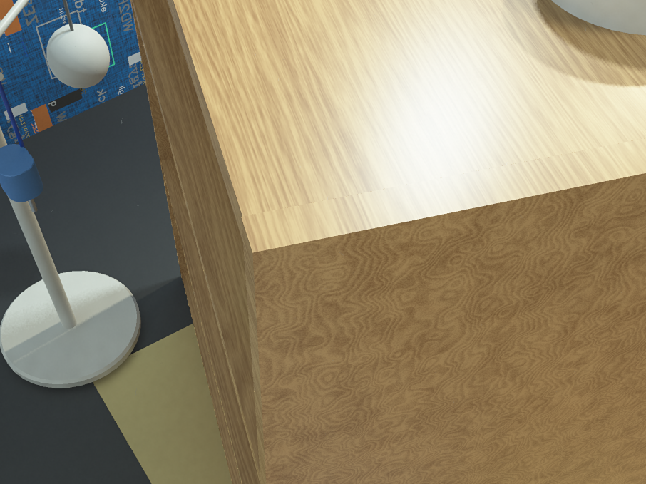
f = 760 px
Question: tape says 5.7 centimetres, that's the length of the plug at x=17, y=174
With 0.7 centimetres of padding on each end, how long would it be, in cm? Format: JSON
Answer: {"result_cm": 7.1}

